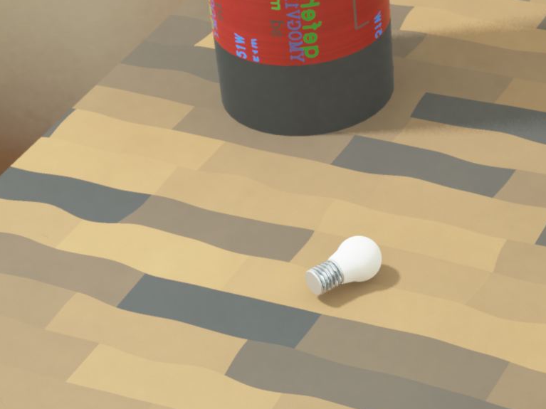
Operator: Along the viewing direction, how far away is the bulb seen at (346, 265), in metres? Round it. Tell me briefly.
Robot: Depth: 0.72 m.
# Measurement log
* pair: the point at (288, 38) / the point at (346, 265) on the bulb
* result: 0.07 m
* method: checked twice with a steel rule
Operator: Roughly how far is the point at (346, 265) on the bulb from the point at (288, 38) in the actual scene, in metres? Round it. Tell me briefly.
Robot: Straight line: 0.07 m.
